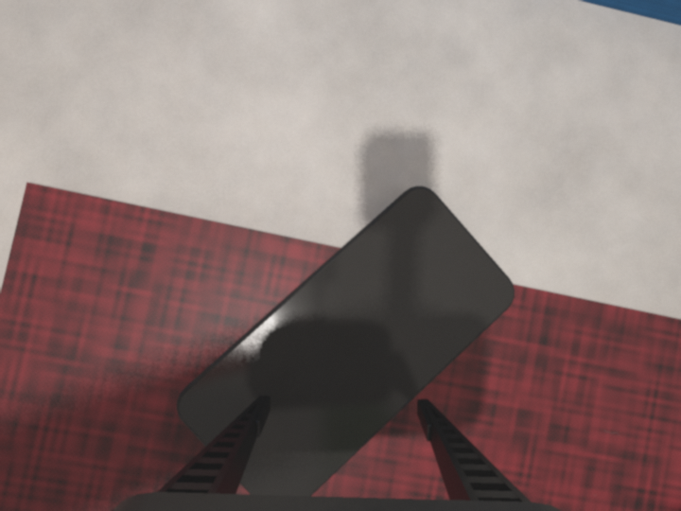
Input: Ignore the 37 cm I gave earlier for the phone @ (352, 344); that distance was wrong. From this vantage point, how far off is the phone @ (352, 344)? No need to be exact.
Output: 14 cm
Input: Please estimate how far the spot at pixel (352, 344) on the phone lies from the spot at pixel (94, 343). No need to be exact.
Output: 12 cm
